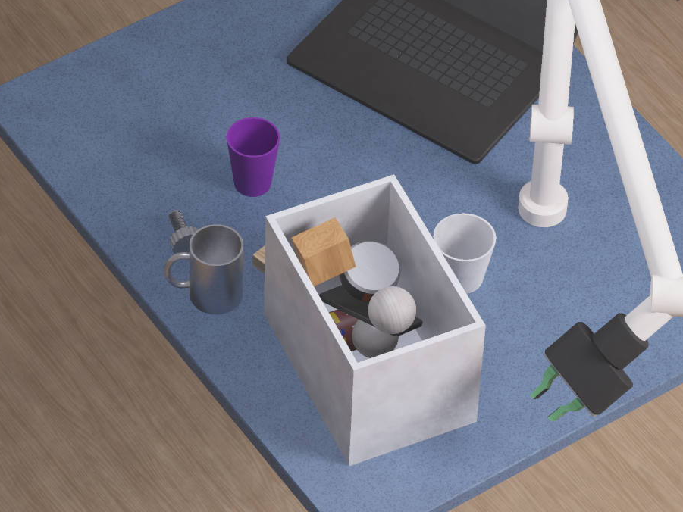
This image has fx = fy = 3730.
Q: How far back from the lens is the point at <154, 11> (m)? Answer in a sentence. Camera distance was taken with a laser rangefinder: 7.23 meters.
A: The depth of the point at <154, 11> is 7.23 meters.
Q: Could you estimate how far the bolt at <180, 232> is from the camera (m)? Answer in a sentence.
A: Along the camera's viewing axis, the bolt at <180, 232> is 5.79 meters out.
